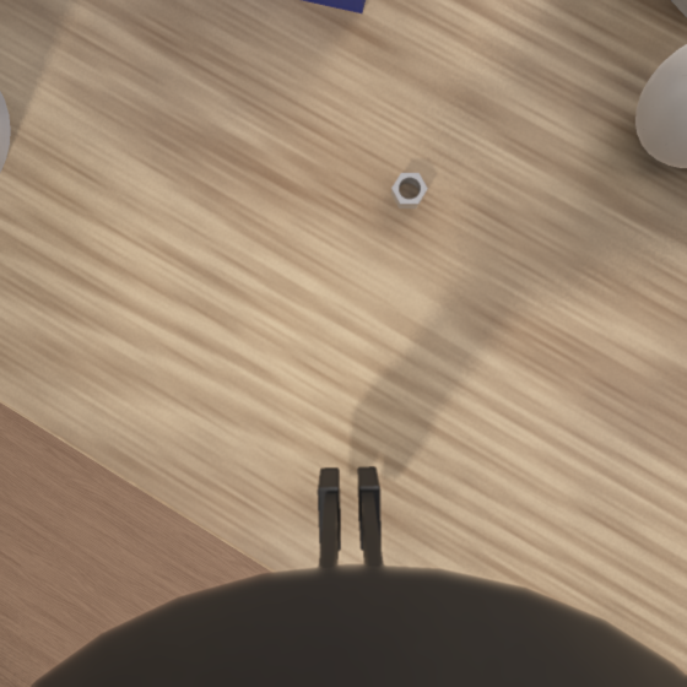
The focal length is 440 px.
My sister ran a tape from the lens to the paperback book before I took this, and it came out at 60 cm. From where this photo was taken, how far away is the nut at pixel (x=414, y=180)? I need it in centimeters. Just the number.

13.9

